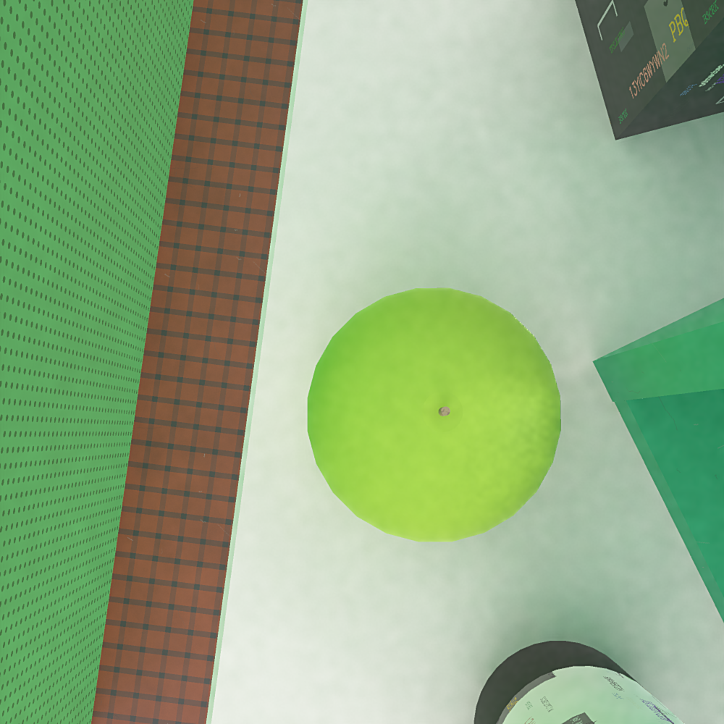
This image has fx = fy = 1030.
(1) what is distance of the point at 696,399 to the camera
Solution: That's 350 mm.
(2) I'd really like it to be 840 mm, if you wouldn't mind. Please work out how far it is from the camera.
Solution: 350 mm.
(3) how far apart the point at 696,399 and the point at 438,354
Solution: Approximately 109 mm.
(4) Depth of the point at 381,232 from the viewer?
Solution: The point at 381,232 sits about 370 mm away.
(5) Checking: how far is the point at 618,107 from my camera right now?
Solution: 359 mm from the camera.
